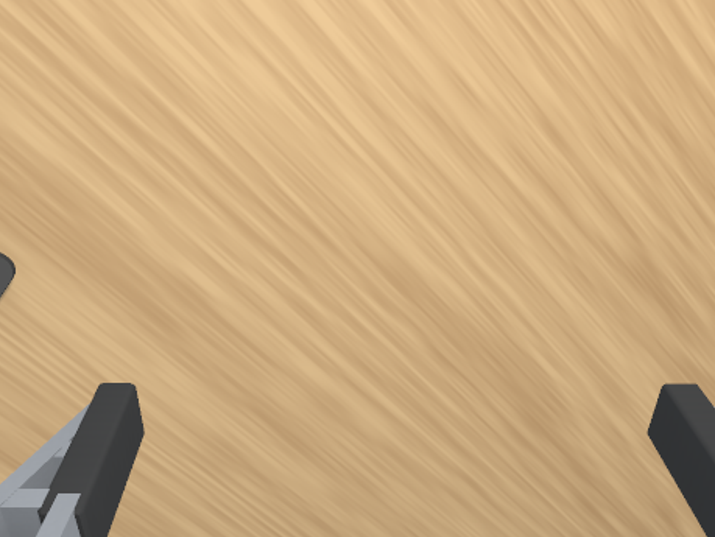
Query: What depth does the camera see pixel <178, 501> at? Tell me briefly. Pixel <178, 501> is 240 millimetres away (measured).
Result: Pixel <178, 501> is at a depth of 240 millimetres.
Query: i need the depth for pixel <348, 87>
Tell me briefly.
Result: The depth of pixel <348, 87> is 208 millimetres.
